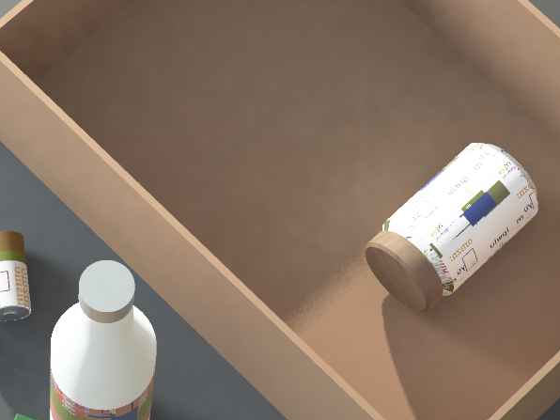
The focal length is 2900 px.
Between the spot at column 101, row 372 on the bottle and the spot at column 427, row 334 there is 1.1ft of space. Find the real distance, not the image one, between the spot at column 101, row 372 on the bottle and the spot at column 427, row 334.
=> 1.1ft
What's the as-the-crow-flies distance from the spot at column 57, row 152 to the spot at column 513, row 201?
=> about 1.1ft
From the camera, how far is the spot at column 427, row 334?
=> about 7.4ft
